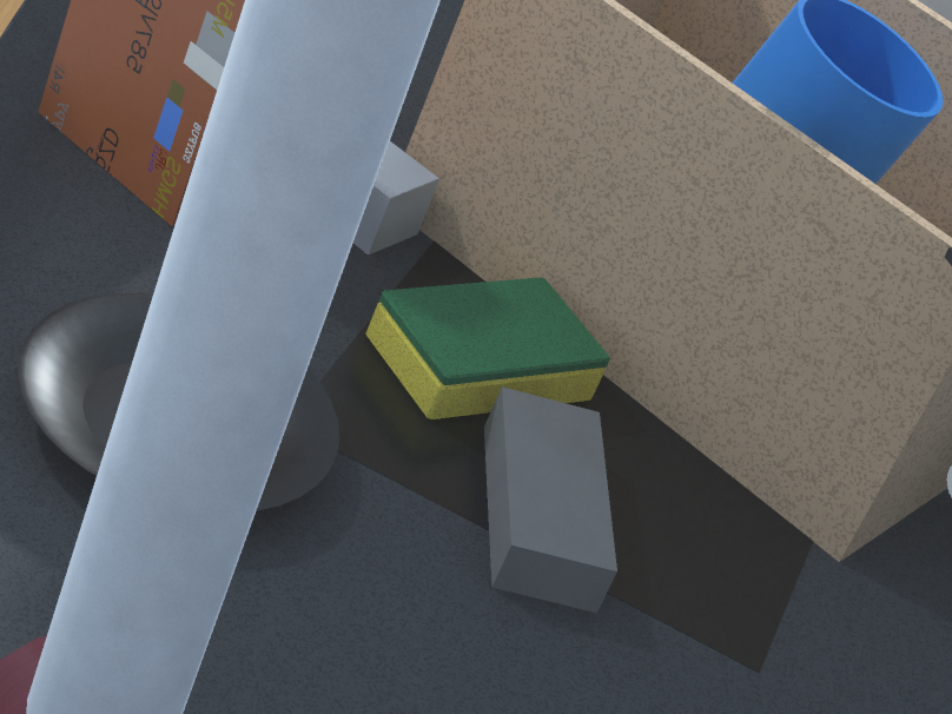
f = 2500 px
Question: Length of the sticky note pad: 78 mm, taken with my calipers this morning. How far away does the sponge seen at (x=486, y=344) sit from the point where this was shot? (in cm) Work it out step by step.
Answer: Real span ≈ 10.5 cm
Endpoints: (383, 357), (594, 338)
Span in the image = √((594 − 383)² + (357 − 338)²) = 212 px
Depth = focal length × real span / span in the image = 2500 × 10.5 / 212 = 123.8 cm
